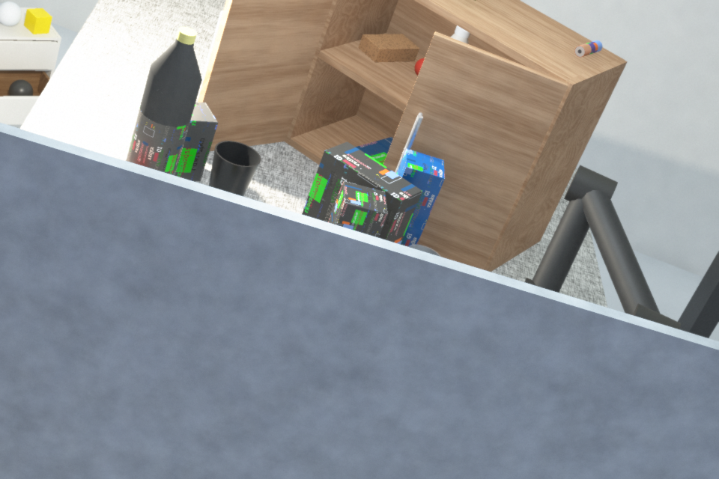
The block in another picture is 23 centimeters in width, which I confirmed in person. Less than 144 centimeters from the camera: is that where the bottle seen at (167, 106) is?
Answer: no
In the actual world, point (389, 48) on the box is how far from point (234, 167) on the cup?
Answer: about 46 centimeters
